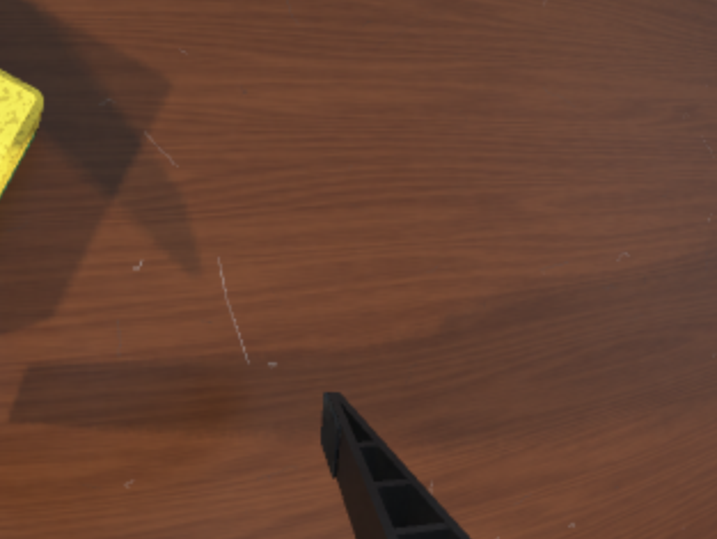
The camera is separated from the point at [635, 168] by 26.5 centimeters.
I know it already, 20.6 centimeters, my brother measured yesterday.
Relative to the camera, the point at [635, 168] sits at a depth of 20.6 centimeters.
